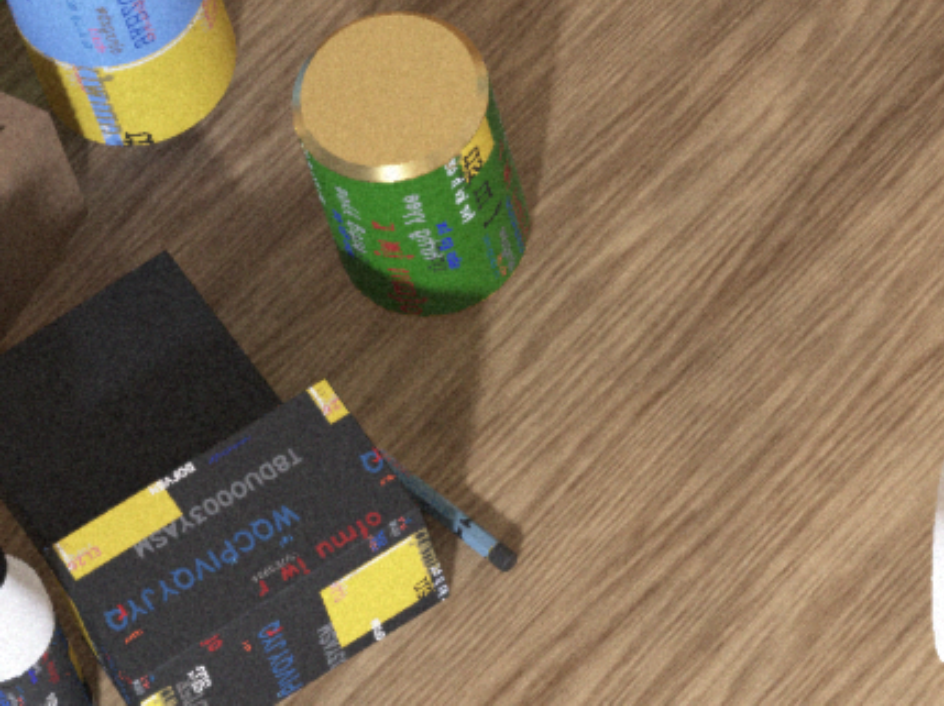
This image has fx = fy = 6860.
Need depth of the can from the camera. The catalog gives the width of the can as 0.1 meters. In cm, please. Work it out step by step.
Actual size ≈ 10.0 cm, as given
Endpoints: (320, 194), (504, 133)
Size in the image = √((504 − 320)² + (194 − 133)²) = 194 px
Distance = focal length × actual size / size in the image = 6860 × 10.0 / 194 = 353.6 cm
